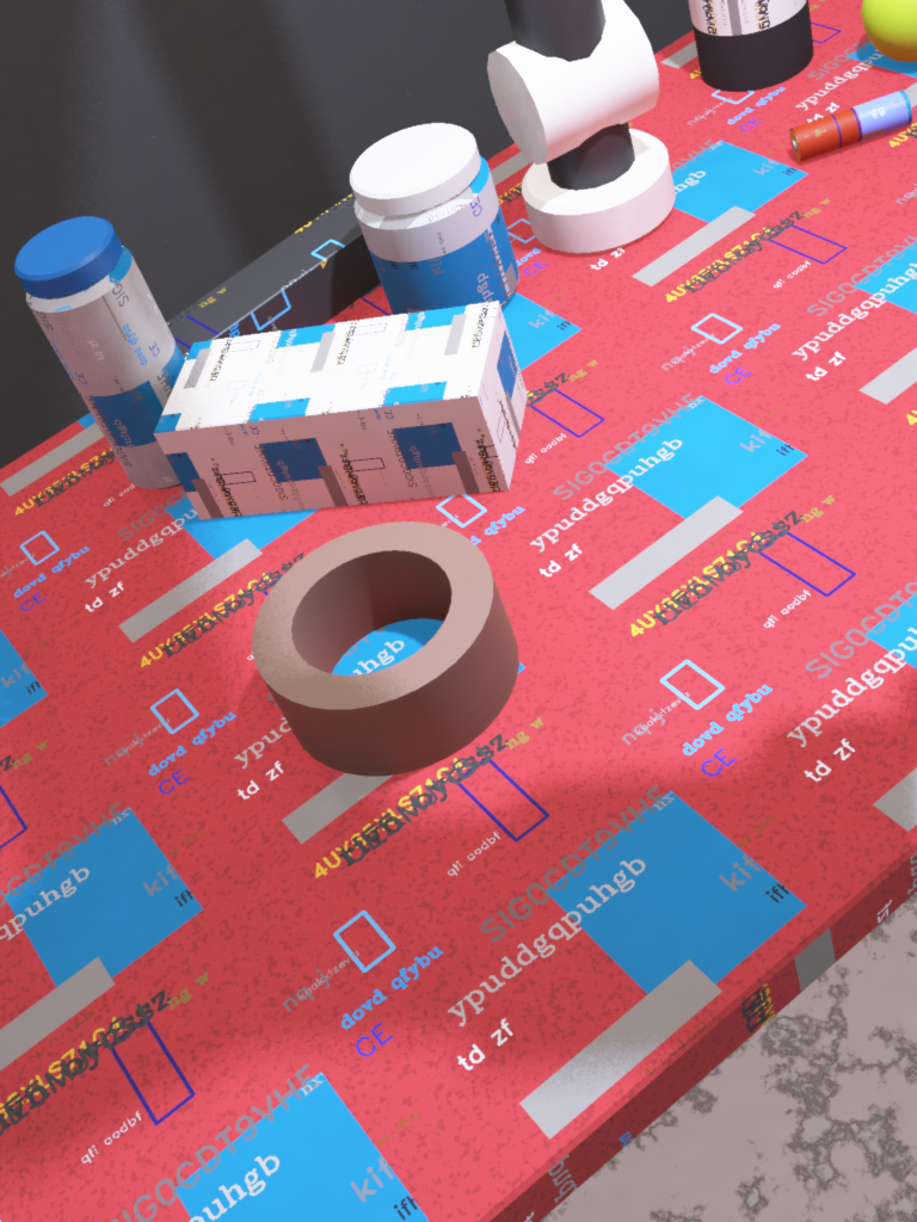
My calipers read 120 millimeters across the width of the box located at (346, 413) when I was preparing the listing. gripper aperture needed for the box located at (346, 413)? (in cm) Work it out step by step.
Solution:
Real size = 12.0 cm (your figure)
So the width is 12.0 cm.
